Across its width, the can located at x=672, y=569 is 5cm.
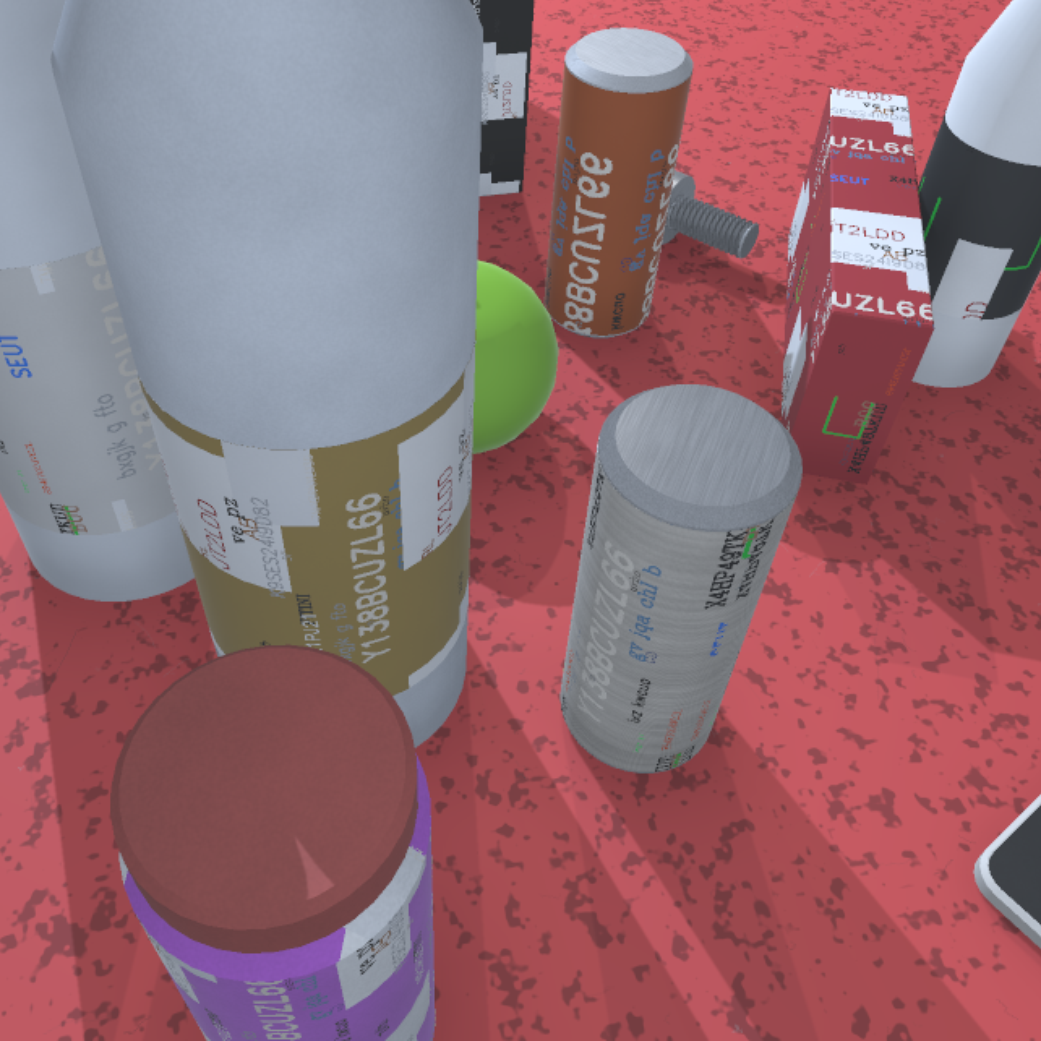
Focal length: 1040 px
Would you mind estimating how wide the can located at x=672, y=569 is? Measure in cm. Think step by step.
Real size = 5.0 cm (your figure)
No estimate is needed, so the answer is 5.0 cm.
